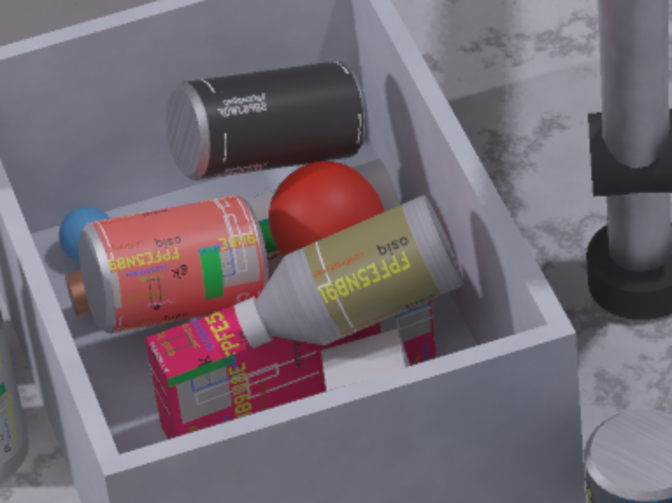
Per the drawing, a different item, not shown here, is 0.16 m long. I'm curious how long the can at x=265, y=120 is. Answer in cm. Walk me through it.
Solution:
Distance: about 238.8 cm
Edge pixels: (166, 134), (366, 105)
Apparent size = sqrt((366 - 166)^2 + (134 - 105)^2) = 202 px
Focal length: about 3580 px
Actual size = distance * apparent size / focal length = 238.8 * 202 / 3580 = 13.5 cm
